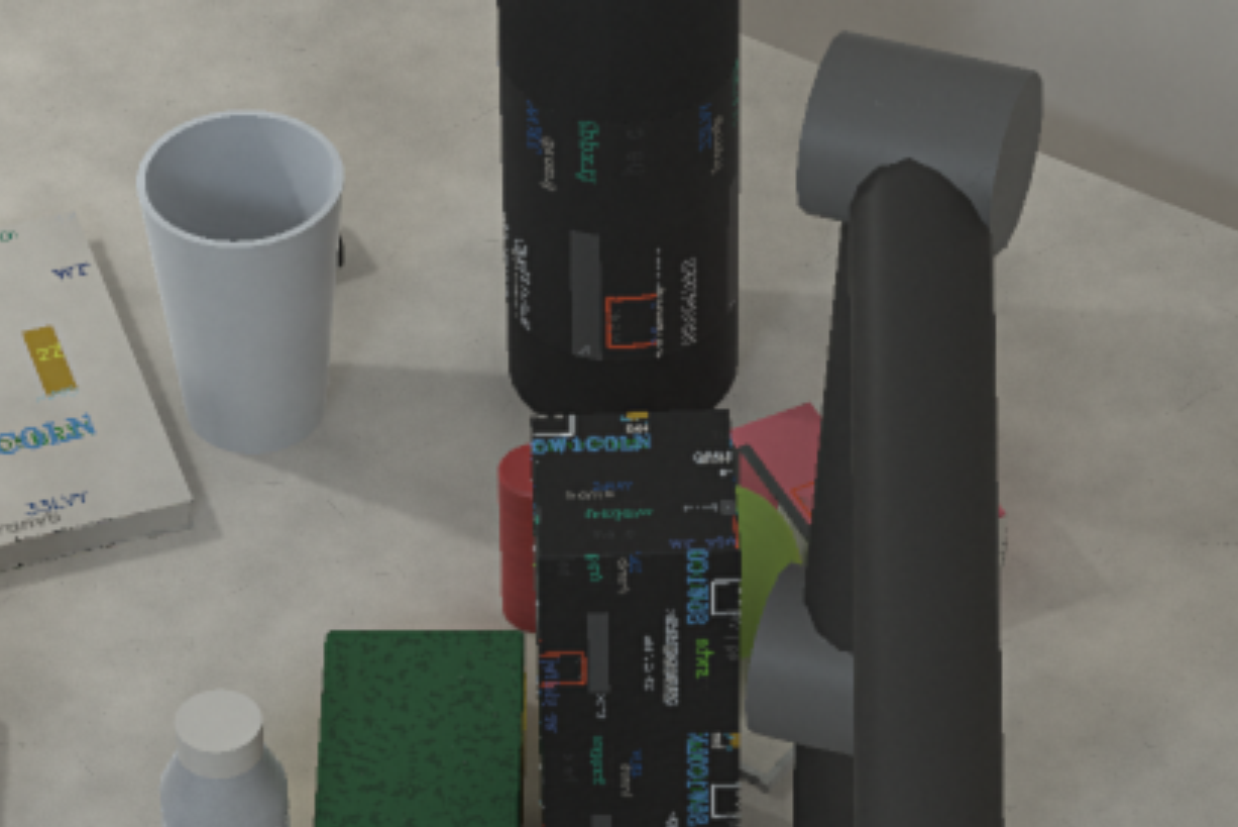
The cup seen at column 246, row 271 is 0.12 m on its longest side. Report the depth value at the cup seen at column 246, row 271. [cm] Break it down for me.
Physical size ≈ 12.0 cm (as stated)
Endpoints: (225, 114), (296, 442)
Size in pixels = √((296 − 225)² + (442 − 114)²) = 336 px
Focal length ≈ 6690 px
Depth = focal length × physical size / size in pixels = 6690 × 12.0 / 336 = 238.9 cm
